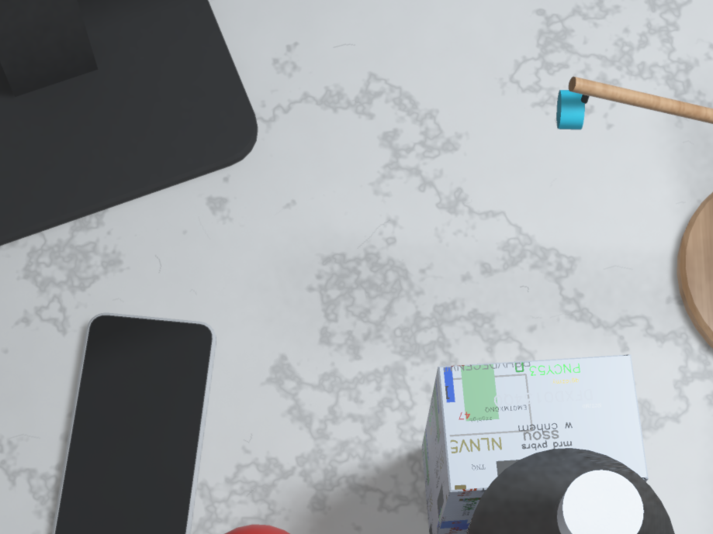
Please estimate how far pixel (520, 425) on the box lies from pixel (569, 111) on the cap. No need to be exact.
15 centimeters
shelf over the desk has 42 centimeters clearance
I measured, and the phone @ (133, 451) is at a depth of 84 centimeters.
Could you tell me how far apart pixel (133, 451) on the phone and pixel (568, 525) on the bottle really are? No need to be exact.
36 centimeters
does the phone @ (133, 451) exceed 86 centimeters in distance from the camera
No
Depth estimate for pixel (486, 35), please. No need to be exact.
95 centimeters
